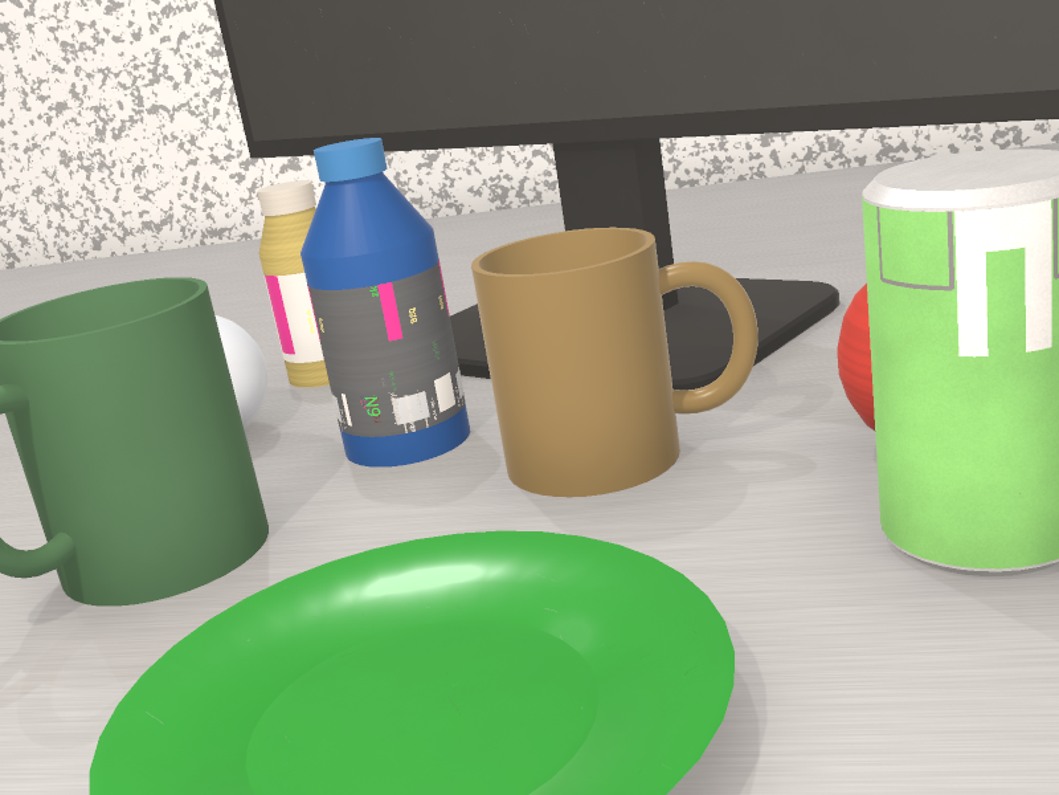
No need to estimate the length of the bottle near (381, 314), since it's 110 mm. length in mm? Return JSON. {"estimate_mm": 110}
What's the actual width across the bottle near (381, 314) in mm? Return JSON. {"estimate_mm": 45}
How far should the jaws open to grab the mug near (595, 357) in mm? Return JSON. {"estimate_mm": 83}
